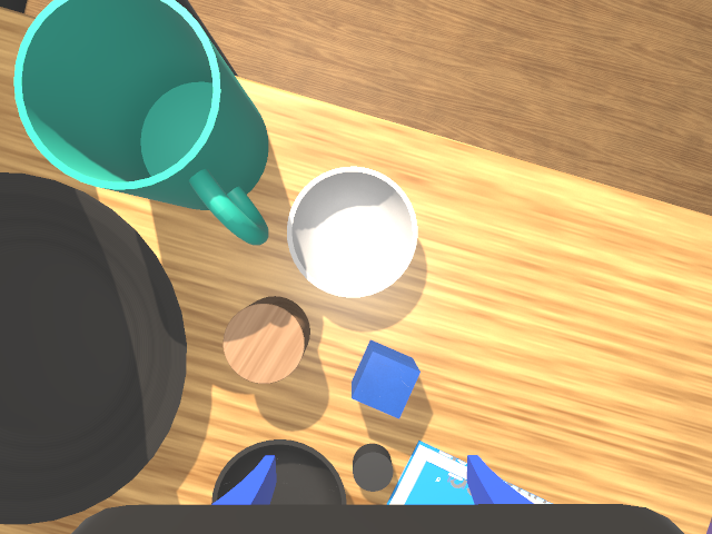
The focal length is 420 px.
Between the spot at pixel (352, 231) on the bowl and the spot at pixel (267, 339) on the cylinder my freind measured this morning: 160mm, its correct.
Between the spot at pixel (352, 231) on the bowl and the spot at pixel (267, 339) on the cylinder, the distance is 160mm.
